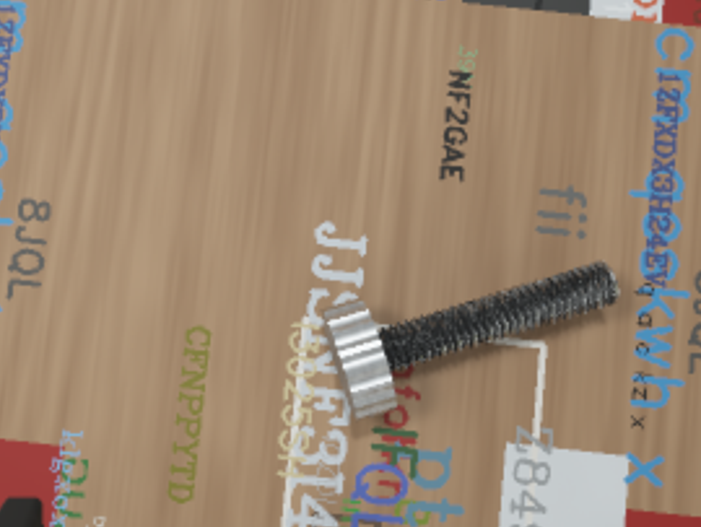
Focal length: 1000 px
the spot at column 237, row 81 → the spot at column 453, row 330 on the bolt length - 7.3 centimetres.
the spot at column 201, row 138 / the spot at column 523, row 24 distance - 7.7 centimetres.
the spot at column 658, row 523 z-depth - 22.5 centimetres.
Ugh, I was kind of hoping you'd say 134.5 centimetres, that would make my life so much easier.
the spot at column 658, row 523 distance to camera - 22.5 centimetres.
